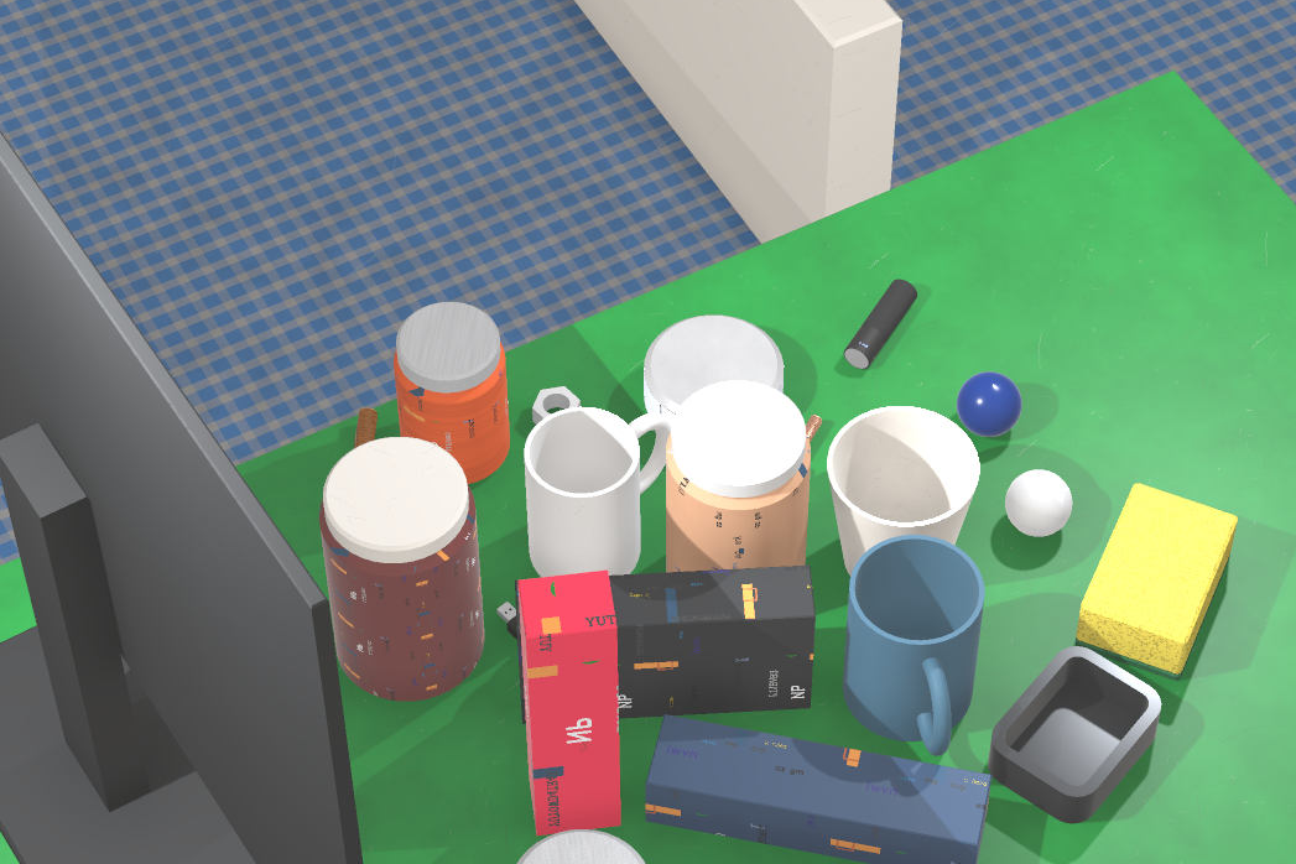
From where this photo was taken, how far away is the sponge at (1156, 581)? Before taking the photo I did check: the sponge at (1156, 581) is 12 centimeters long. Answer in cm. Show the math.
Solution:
Real size = 12.0 cm (given)
Opposite edges: (1122, 661), (1188, 500)
Size in the image = sqrt((1188 - 1122)^2 + (661 - 500)^2) = 174 px
Focal length: about 3420 px
Distance from the camera = focal length * real size / size in the image = 3420 * 12.0 / 174 = 235.9 cm
